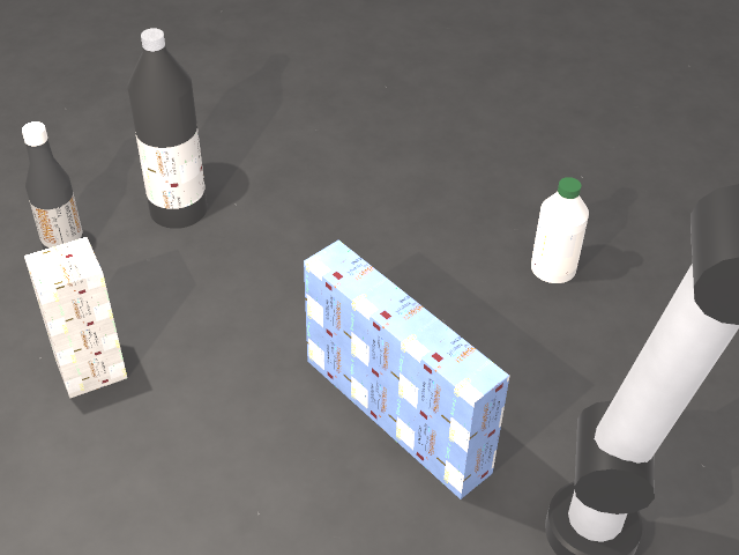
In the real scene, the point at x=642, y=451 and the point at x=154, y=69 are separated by 80 centimeters, point to point.
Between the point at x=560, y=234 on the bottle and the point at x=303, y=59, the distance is 67.5 centimeters.
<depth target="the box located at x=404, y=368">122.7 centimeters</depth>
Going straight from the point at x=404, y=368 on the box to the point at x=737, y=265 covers 46 centimeters.
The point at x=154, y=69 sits 142.2 centimeters from the camera.
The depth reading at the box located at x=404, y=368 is 122.7 centimeters.
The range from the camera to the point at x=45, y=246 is 151.7 centimeters.
